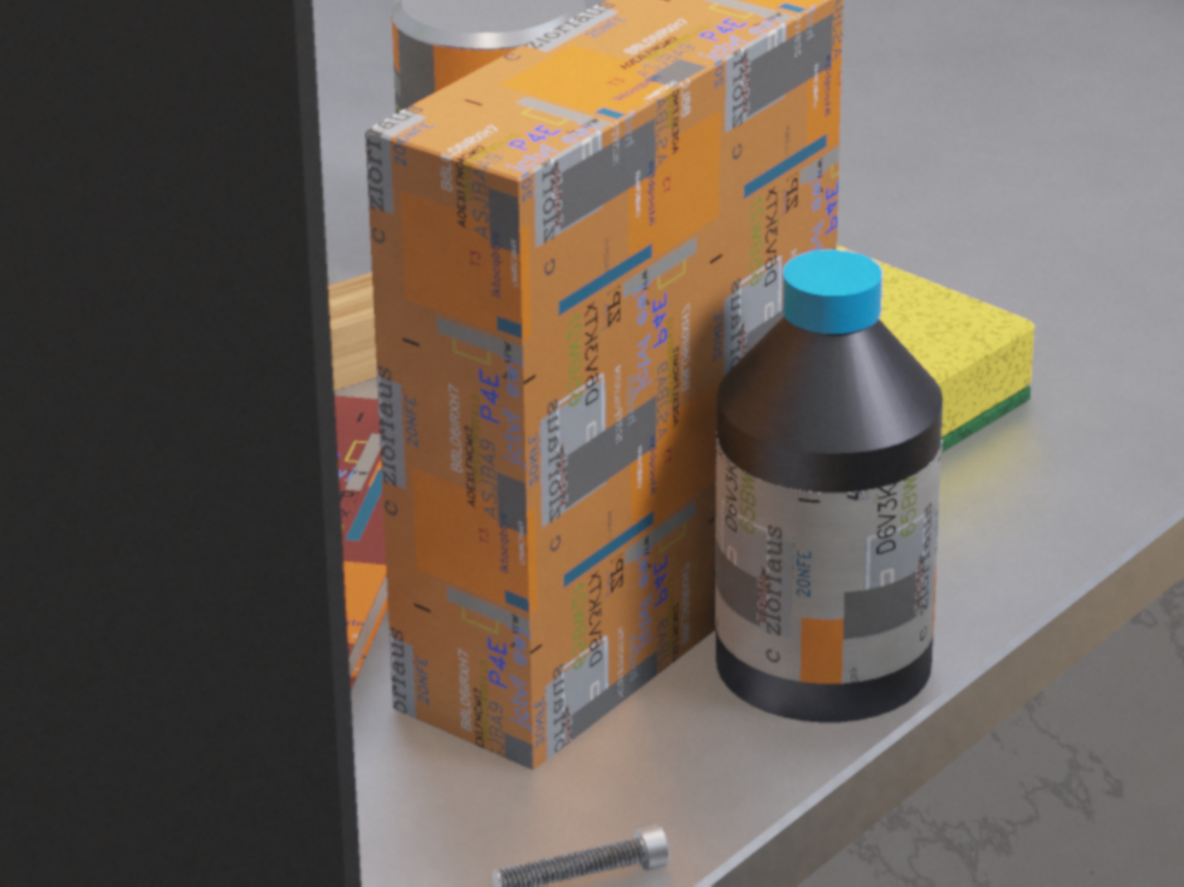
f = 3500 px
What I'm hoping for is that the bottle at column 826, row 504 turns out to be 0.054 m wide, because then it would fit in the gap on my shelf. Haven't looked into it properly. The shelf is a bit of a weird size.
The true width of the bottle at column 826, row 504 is 0.068 m.
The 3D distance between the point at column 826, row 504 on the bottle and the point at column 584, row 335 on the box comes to 0.095 m.
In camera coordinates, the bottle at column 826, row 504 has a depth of 1.061 m.
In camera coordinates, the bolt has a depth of 1.029 m.
